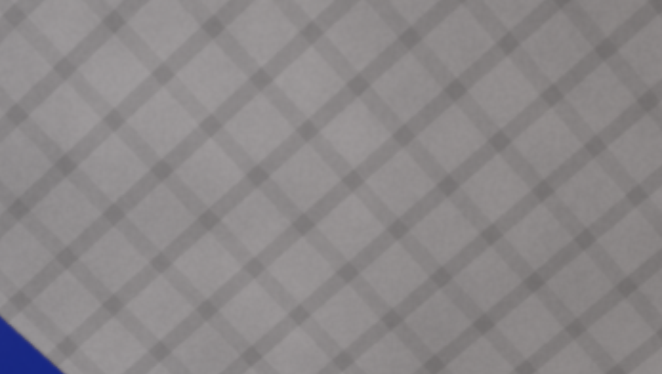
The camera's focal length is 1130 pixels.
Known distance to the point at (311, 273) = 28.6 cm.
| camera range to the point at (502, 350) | 28.9 cm |
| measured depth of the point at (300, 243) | 28.5 cm |
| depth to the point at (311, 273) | 28.6 cm |
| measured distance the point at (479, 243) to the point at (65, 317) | 10.8 cm |
